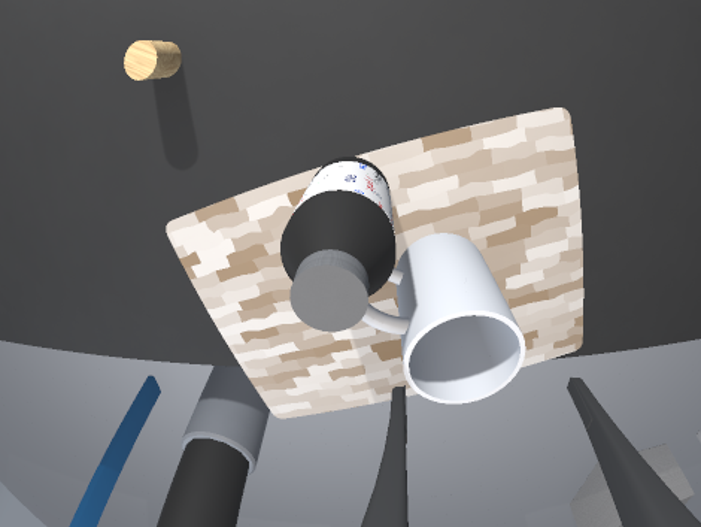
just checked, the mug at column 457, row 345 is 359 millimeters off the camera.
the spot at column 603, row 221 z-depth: 358 millimeters
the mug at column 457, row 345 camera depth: 359 millimeters
